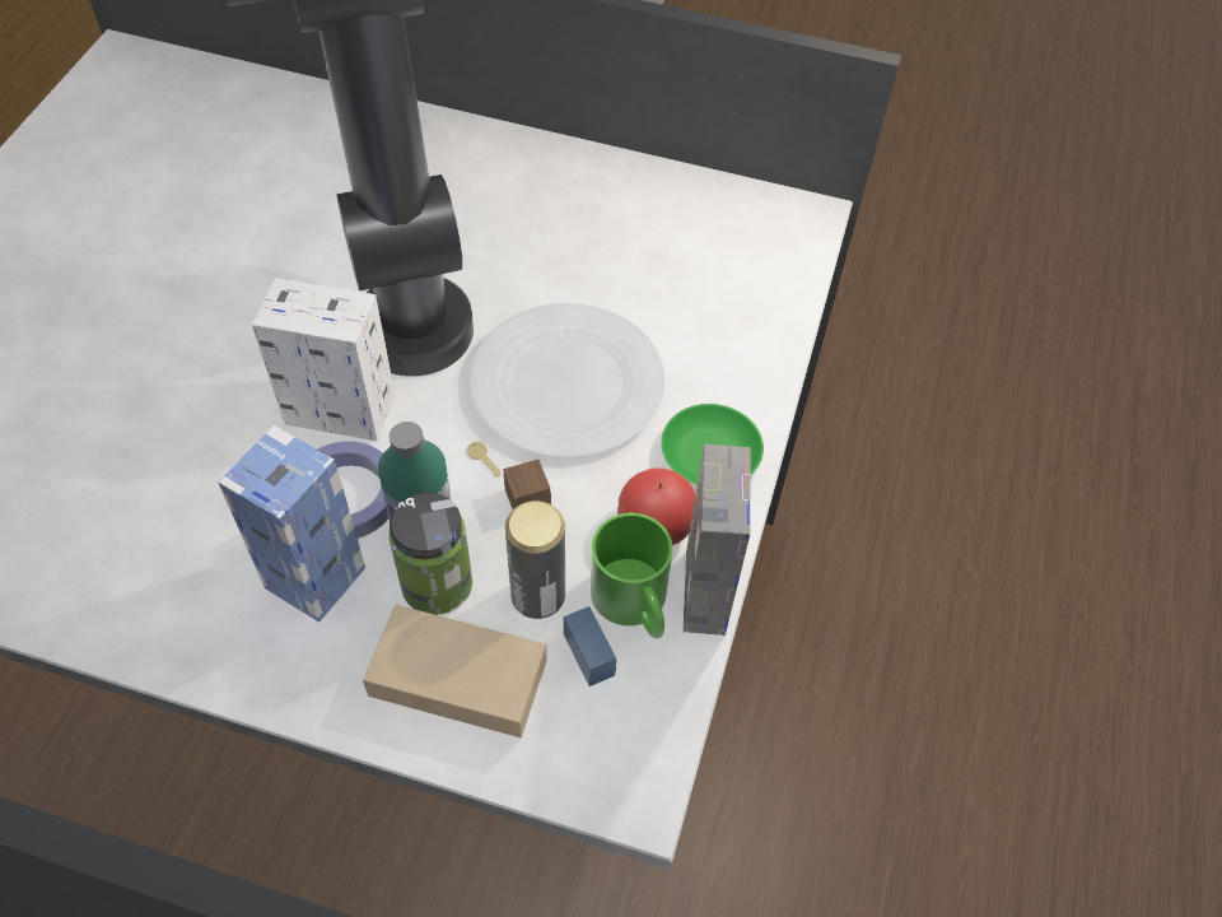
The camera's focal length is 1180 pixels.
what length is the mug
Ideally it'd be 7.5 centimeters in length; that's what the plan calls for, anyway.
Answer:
10.6 centimeters.
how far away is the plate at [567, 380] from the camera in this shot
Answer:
129.4 centimeters.
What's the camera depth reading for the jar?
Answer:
103.6 centimeters.
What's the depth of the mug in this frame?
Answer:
116.7 centimeters.
